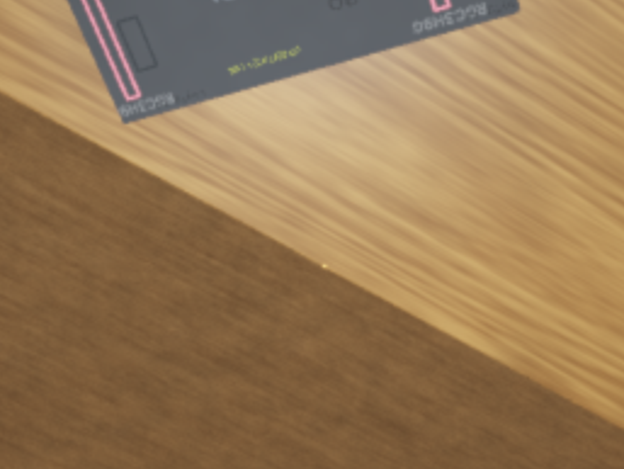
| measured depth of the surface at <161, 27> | 0.34 meters |
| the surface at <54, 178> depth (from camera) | 1.49 meters |
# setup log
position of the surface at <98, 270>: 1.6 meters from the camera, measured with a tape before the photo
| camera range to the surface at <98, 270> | 1.6 meters |
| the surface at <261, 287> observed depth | 1.63 meters |
